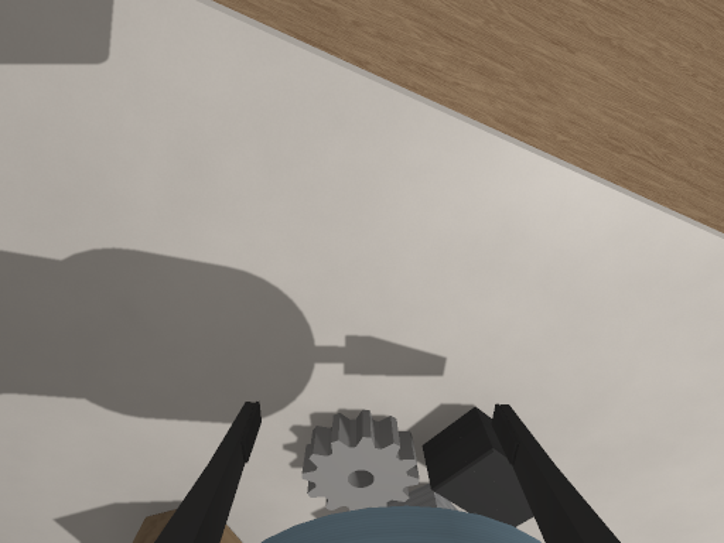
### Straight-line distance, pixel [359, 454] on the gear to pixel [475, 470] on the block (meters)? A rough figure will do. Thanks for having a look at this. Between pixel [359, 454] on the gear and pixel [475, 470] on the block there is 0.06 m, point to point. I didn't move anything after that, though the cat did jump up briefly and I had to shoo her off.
0.06 m

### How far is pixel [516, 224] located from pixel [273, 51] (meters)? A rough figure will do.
0.12 m

